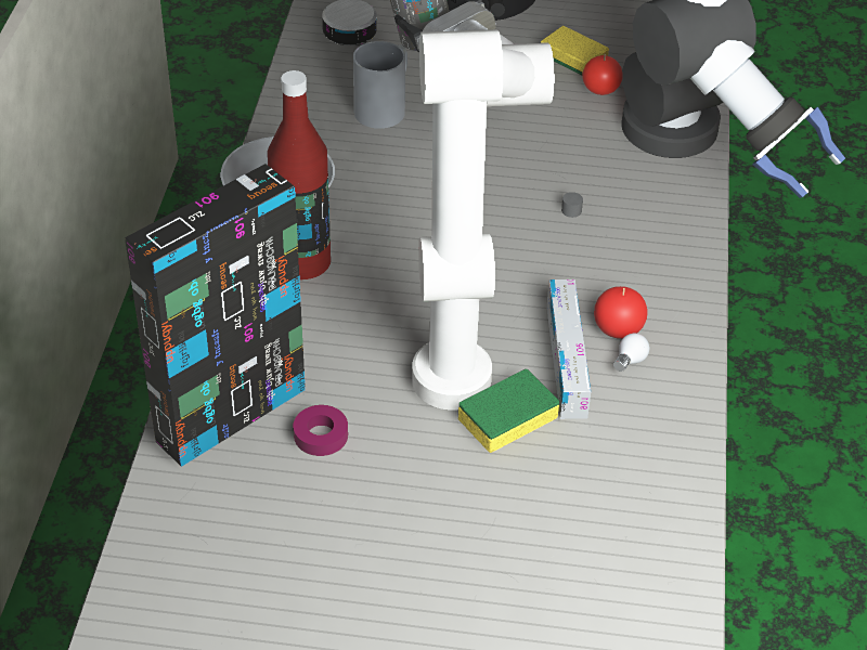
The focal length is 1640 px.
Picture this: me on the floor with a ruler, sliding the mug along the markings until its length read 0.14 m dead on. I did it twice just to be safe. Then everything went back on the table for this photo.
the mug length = 0.14 m
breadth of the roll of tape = 0.07 m
